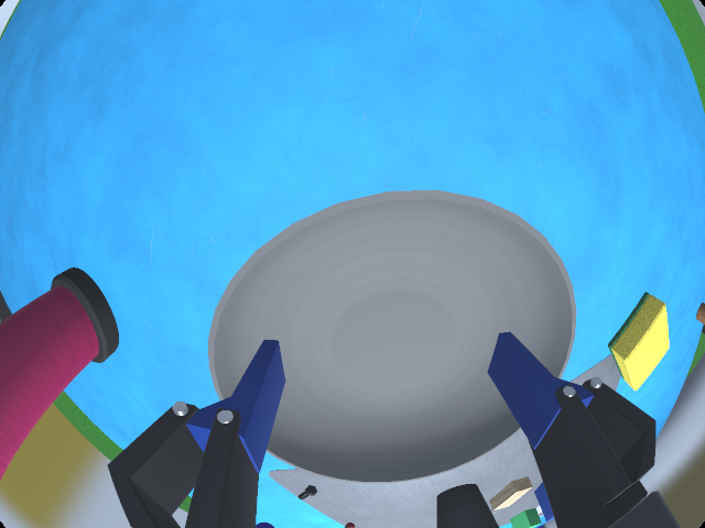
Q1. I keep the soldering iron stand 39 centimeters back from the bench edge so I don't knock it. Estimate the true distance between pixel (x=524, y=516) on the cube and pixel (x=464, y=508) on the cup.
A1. roughly 40.5 centimeters

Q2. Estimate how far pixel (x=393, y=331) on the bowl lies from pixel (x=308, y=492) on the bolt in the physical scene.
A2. roughly 23.9 centimeters

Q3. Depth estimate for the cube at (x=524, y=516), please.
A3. roughly 33.2 centimeters

